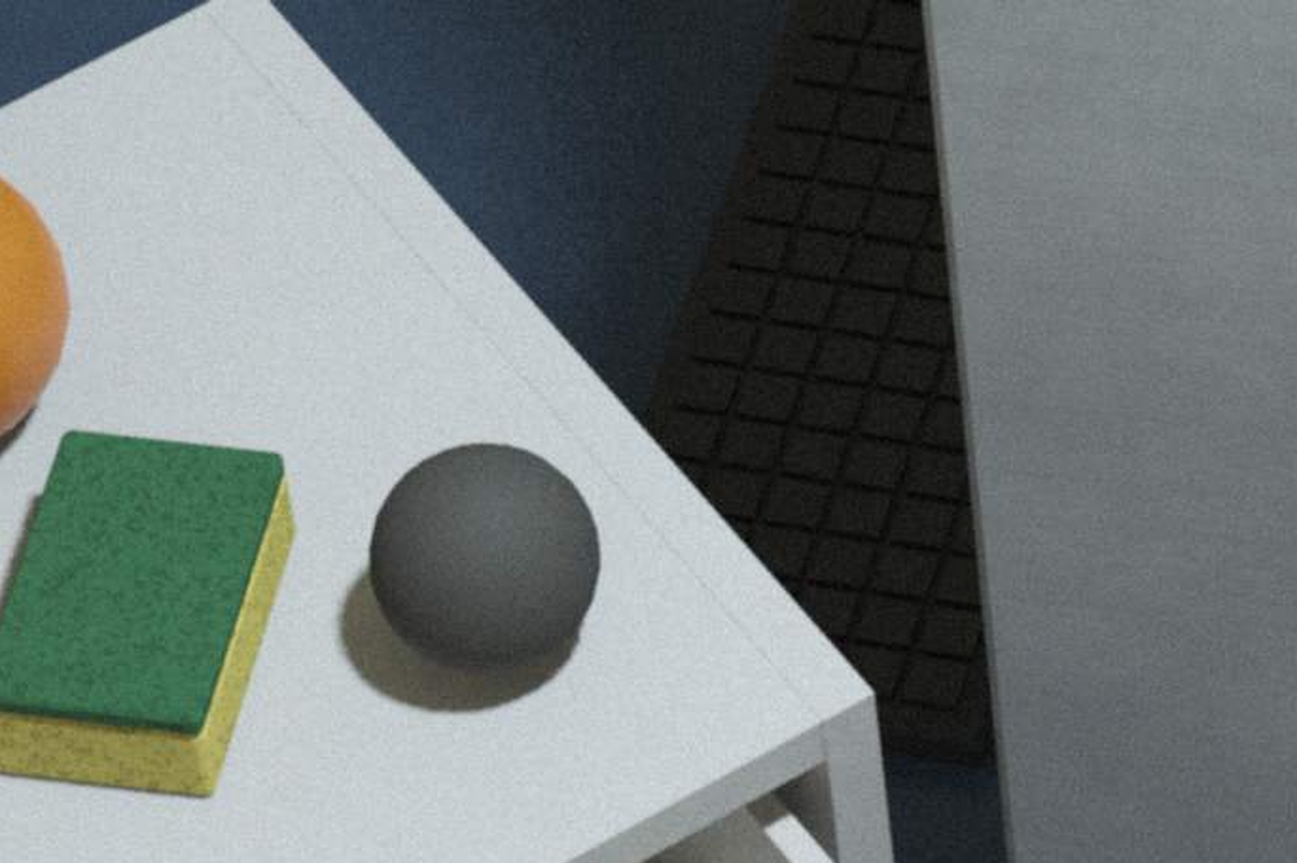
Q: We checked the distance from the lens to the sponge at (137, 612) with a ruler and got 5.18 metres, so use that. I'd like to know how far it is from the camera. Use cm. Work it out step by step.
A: Distance = 518.0 cm (given)
There's nothing to calculate: the depth is 518.0 cm.
